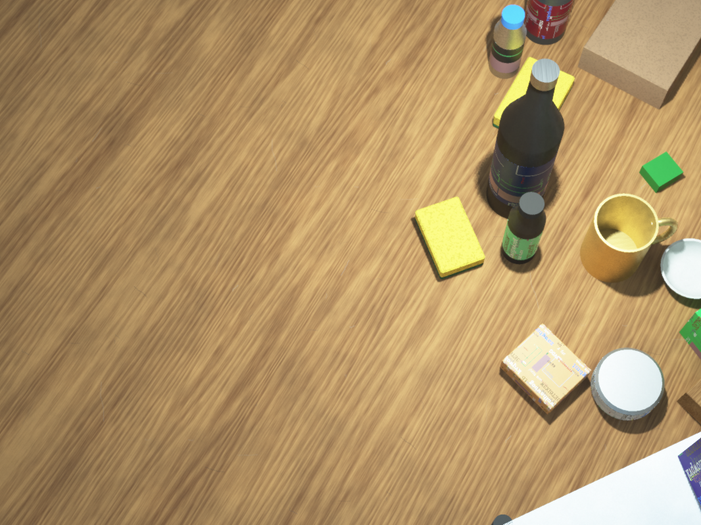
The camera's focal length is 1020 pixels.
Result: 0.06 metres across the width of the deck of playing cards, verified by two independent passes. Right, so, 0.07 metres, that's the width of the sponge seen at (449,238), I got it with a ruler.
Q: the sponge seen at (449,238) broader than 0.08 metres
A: No.
